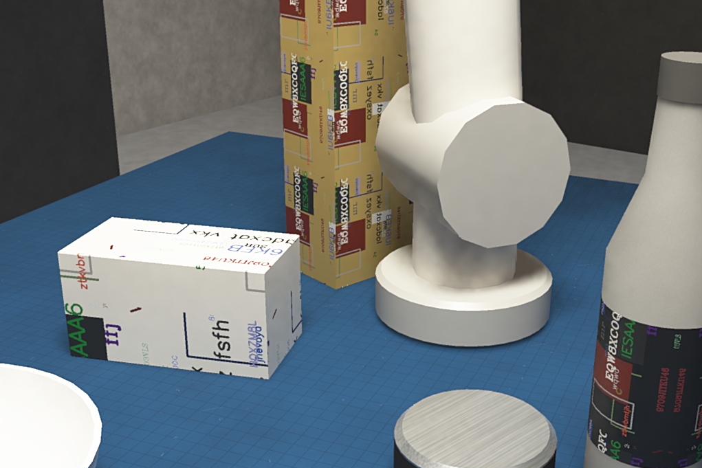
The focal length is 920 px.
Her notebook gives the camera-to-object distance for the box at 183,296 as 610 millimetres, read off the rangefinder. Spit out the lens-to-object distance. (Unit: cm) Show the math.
Depth = 61.0 cm (from the question)
Answer: 61.0 cm
